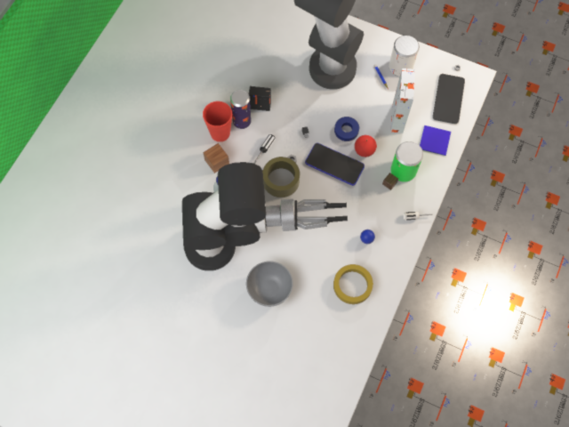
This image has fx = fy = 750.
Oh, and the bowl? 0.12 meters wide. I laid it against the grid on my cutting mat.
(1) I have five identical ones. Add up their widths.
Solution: 0.6 meters
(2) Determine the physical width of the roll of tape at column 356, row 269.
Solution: About 0.11 meters
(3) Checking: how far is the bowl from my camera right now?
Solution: About 2.05 meters
